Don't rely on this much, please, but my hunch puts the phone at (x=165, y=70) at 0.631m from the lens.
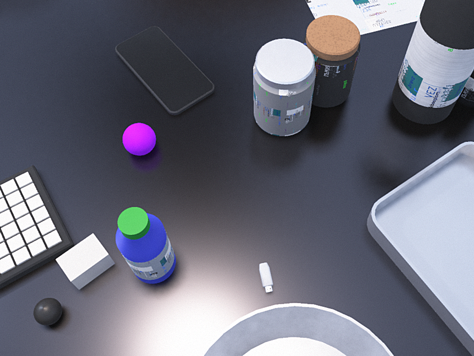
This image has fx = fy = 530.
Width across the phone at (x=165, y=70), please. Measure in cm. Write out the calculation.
Depth ≈ 77.6 cm
Edge pixels: (145, 86), (183, 52)
Apparent size = sqrt((183 - 145)^2 + (86 - 52)^2) = 51 px
Physical size = depth * apparent size / focal length = 77.6 * 51 / 530 = 7.5 cm
